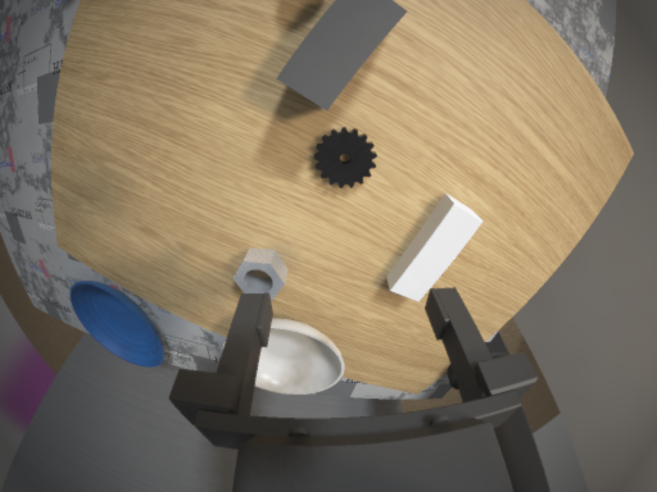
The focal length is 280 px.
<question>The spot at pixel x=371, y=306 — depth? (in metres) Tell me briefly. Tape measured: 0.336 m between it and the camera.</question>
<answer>Based on your figure, 0.336 m.</answer>
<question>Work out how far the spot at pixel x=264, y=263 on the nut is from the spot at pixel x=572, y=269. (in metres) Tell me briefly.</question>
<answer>Straight line: 0.754 m.</answer>
